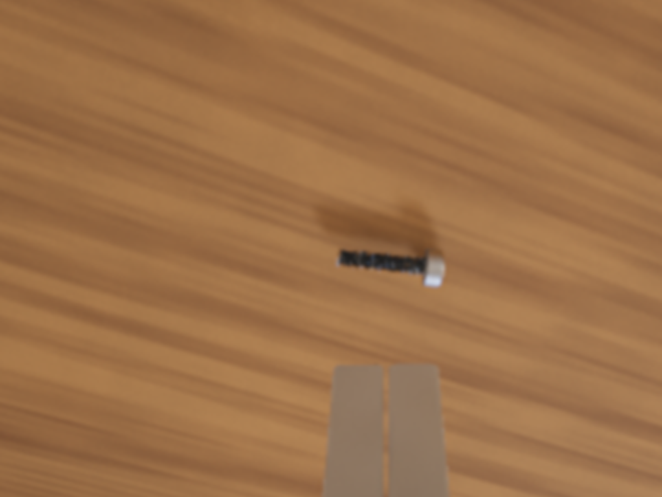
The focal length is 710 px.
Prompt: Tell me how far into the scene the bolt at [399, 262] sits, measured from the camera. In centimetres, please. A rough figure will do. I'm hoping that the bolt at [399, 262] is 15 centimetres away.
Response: roughly 18 centimetres

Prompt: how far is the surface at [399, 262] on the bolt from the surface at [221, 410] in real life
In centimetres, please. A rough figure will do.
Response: roughly 8 centimetres

